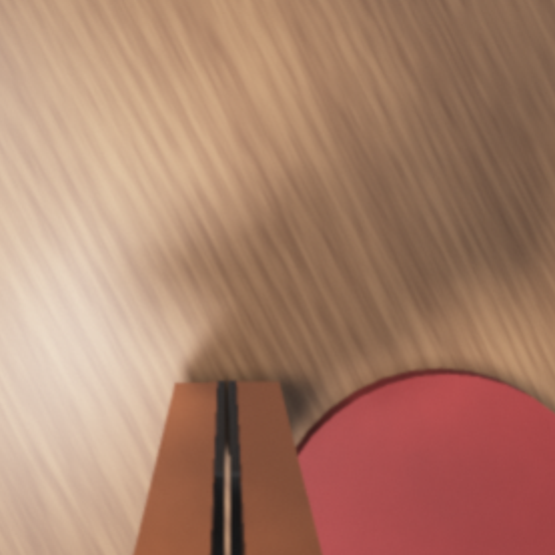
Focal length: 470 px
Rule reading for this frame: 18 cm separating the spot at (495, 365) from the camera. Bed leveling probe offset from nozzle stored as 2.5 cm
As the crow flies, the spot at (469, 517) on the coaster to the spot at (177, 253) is 13 cm.
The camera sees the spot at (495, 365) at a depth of 18 cm.
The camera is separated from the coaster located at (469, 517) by 18 cm.
